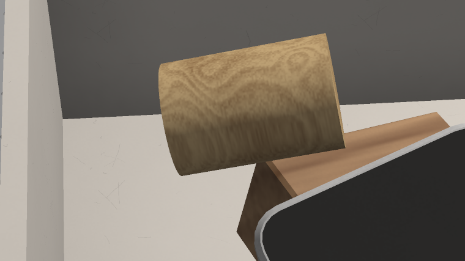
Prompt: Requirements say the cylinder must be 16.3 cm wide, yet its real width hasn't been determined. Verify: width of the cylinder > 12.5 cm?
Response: No

